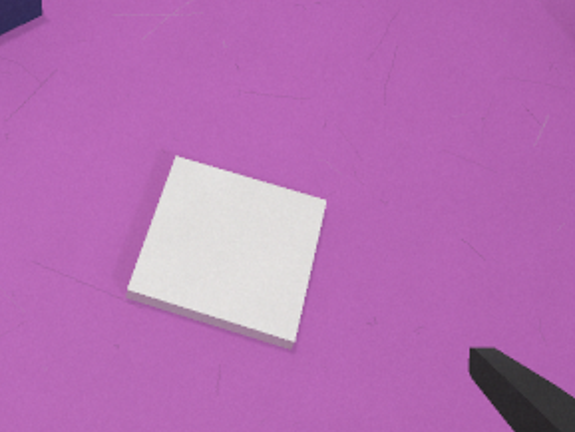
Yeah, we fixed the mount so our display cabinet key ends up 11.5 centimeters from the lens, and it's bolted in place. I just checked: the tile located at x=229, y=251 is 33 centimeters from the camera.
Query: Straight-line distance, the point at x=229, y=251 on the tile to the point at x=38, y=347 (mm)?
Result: around 75 mm
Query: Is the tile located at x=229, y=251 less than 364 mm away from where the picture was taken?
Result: yes
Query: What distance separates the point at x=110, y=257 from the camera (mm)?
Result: around 327 mm
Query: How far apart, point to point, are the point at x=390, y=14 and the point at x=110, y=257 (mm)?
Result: around 182 mm
